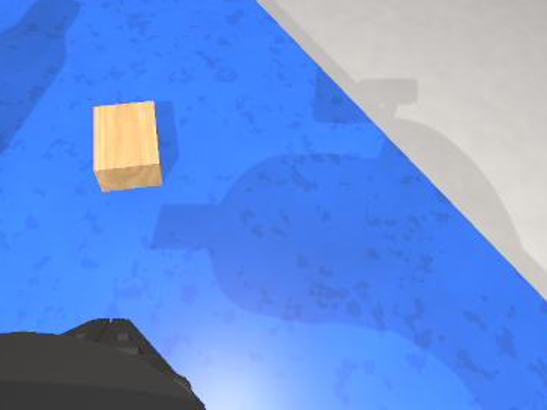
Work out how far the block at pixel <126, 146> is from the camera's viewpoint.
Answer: 8.2 inches
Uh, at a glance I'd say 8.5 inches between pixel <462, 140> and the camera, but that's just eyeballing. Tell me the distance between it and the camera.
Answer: 50.5 inches
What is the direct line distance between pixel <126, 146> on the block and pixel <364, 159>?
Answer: 5 inches
